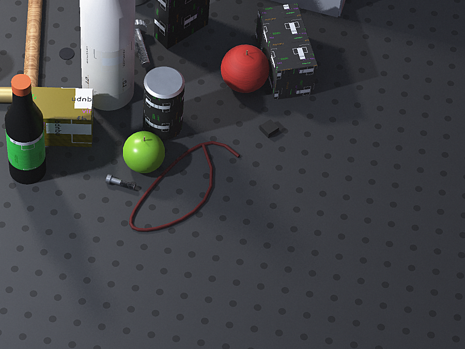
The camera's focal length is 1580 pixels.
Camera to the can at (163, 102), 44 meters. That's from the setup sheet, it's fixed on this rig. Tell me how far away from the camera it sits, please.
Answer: 44 meters can't be right. It looks like about 2.53 meters.
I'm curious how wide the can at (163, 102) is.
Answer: It's about 0.06 meters across.
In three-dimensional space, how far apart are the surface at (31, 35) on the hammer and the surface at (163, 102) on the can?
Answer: I'd say 0.31 meters.
